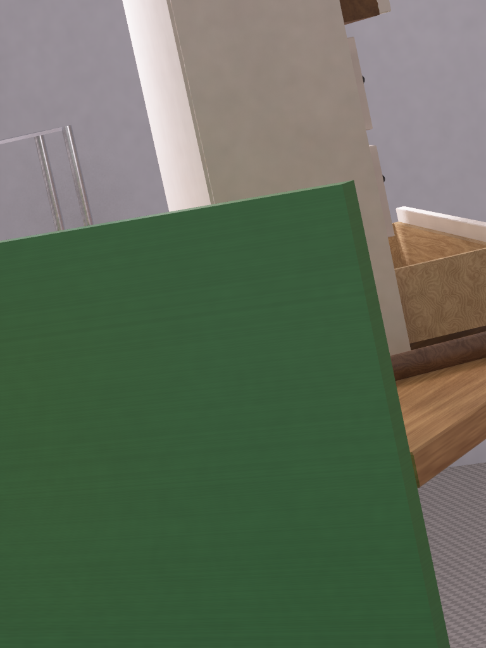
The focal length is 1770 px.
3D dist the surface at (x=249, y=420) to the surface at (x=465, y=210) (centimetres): 347
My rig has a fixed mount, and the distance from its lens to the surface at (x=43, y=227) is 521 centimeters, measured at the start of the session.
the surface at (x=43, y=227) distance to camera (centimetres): 521
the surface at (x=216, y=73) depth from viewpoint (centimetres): 175
